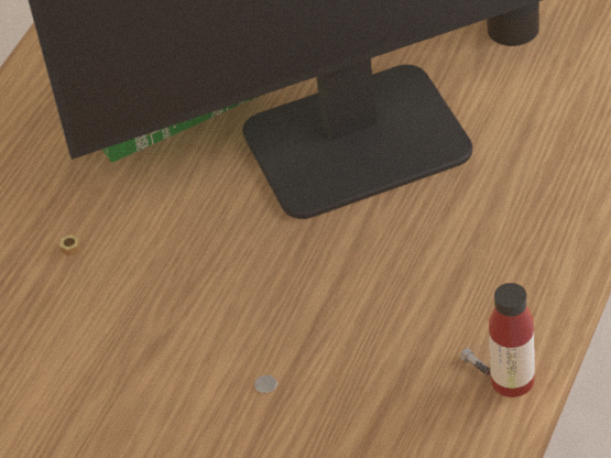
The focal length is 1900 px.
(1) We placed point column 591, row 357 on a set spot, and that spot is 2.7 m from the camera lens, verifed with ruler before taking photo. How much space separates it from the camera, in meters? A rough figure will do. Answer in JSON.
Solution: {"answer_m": 2.7}
